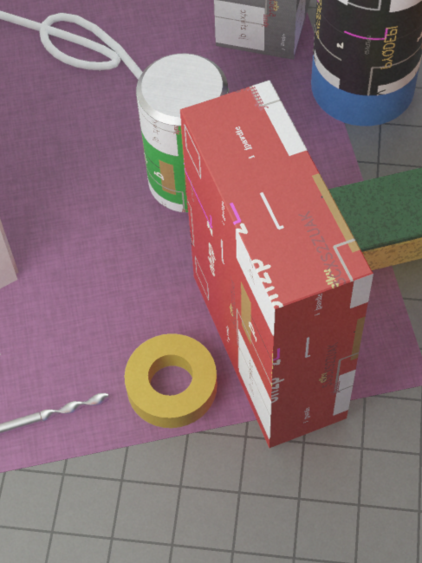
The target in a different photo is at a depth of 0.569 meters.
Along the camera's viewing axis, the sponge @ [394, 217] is 0.854 meters out.
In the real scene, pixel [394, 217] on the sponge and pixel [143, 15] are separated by 0.316 meters, point to point.
